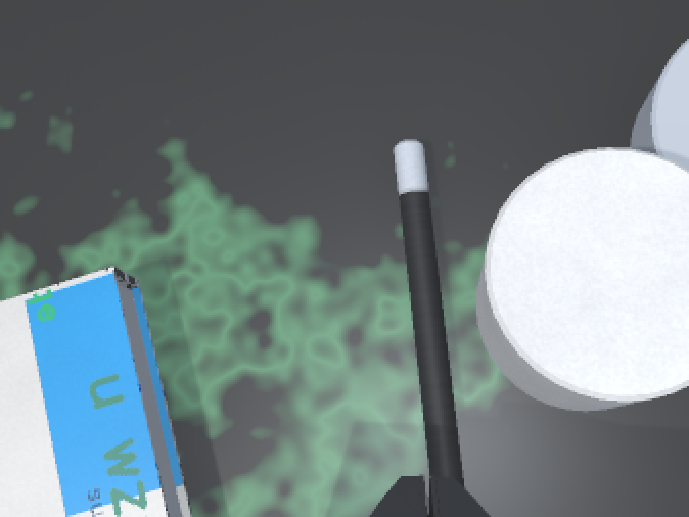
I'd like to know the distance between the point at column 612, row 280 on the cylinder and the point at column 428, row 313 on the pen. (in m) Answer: 0.048 m.
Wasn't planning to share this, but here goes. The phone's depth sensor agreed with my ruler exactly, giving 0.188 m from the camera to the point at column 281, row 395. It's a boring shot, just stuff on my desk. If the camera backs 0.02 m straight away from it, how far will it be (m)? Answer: 0.208 m.
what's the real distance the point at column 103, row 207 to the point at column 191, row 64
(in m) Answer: 0.045 m.
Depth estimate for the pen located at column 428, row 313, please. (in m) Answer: 0.181 m.
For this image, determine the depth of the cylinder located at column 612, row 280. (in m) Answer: 0.144 m.
